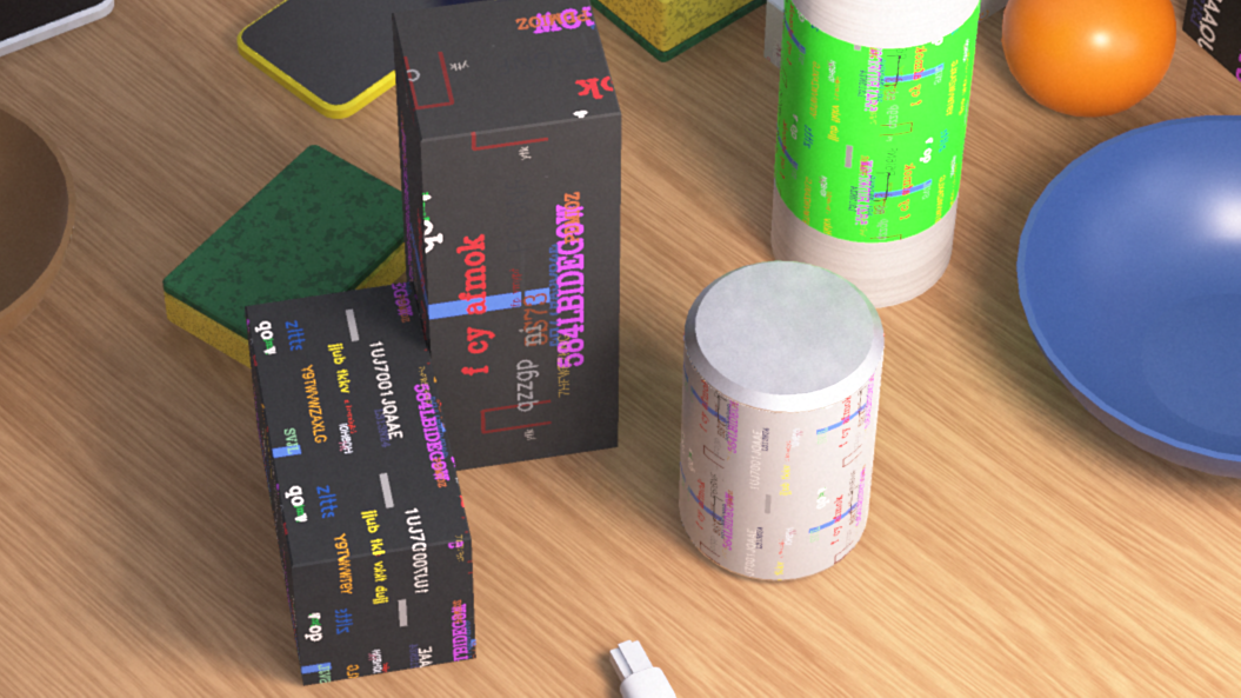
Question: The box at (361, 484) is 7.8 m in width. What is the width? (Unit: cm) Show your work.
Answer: 7.8 m can't be right, so I'll go by the picture.
Distance from the camera: about 130.6 cm
Edge pixels: (269, 498), (454, 465)
Apparent size = sqrt((454 - 269)^2 + (498 - 465)^2) = 188 px
Focal length: about 3530 px
Real size = distance from the camera * apparent size / focal length = 130.6 * 188 / 3530 = 7.0 cm
